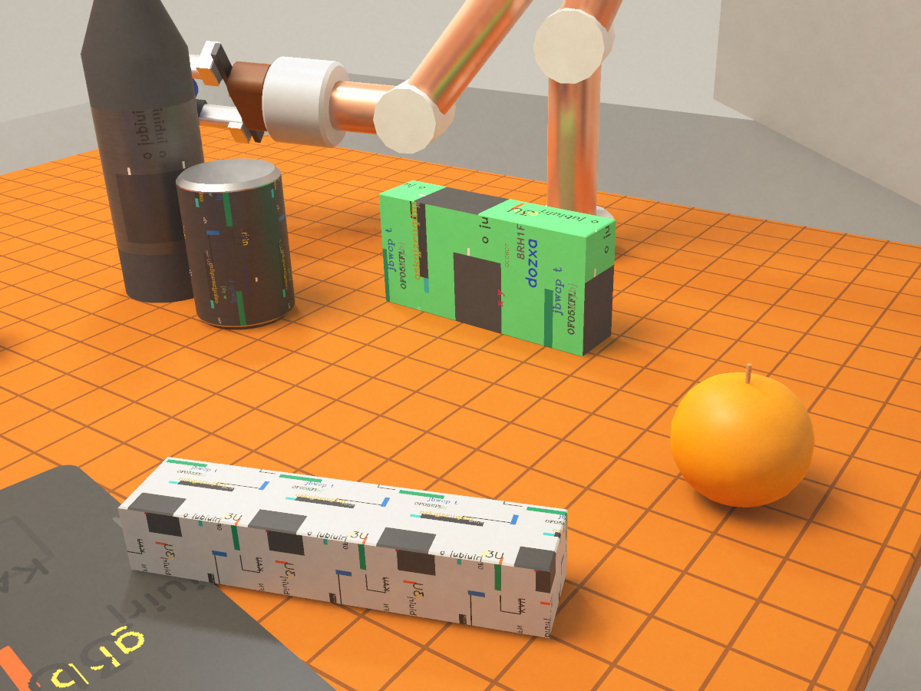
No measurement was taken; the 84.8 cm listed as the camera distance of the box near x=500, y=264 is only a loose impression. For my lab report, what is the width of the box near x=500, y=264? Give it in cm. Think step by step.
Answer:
Depth ≈ 70.0 cm
Opposite edges: (482, 328), (507, 199)
Size in pixels = √((507 - 482)² + (328 - 199)²) = 131 px
Focal length ≈ 980 px
Actual size = depth × size in pixels / focal length = 70.0 × 131 / 980 = 9.4 cm
